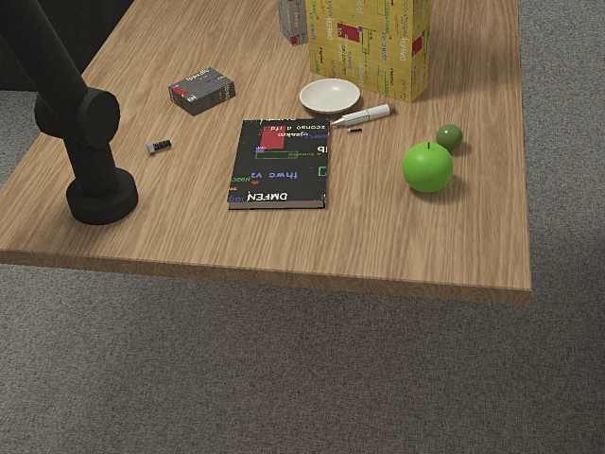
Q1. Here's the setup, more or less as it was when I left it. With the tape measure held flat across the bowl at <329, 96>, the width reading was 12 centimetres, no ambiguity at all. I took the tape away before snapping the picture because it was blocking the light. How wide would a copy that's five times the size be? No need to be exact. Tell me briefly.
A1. Going by the figure you gave, it's 60 centimetres.

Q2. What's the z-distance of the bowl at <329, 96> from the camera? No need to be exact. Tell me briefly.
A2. That's 167 centimetres.

